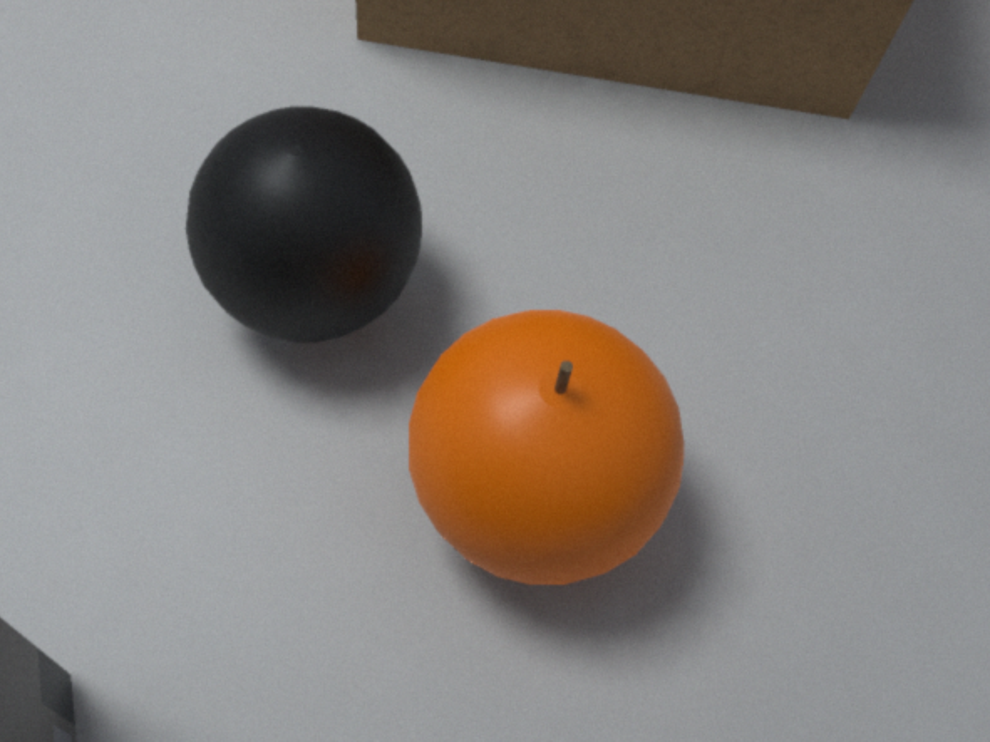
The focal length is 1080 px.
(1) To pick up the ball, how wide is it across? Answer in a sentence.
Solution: It measures about 5.6 cm.
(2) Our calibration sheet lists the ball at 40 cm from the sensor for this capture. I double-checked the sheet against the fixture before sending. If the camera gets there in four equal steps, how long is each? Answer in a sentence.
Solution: That comes to 10 cm.
